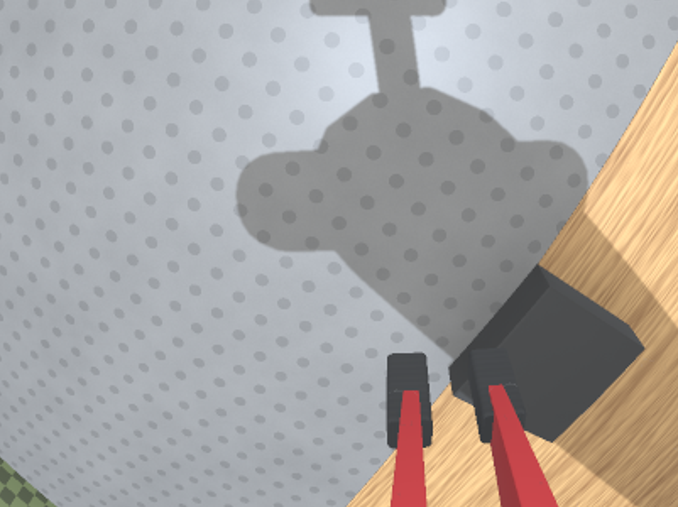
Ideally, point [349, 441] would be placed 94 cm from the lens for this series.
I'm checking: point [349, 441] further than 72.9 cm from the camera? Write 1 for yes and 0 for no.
0

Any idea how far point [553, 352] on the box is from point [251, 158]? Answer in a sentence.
The 3D distance between point [553, 352] on the box and point [251, 158] comes to 14.9 cm.

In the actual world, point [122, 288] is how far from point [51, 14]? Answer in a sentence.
The straight-line distance between point [122, 288] and point [51, 14] is 12.9 cm.

